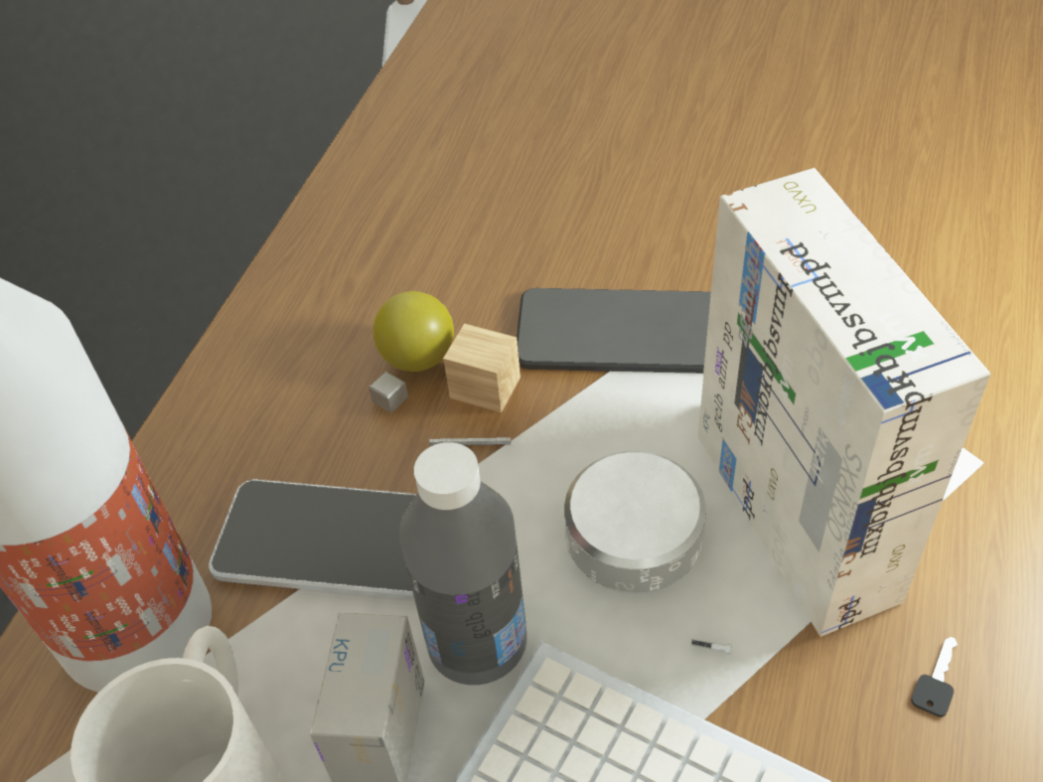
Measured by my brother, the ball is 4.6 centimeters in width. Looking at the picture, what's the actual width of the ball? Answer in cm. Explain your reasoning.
Actual size = 4.6 cm (your figure)
No estimate is needed, so the answer is 4.6 cm.
